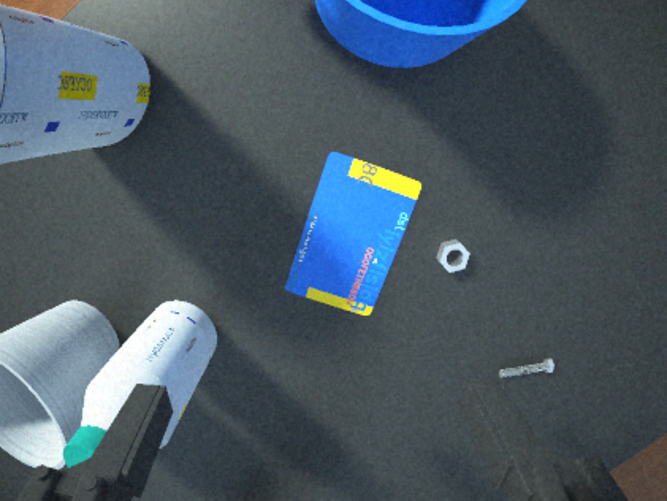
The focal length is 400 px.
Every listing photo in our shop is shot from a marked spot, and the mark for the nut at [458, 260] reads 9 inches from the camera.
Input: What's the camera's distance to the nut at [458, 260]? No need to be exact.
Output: 9 inches.
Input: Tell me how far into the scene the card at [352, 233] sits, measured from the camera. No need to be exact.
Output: 9 inches.
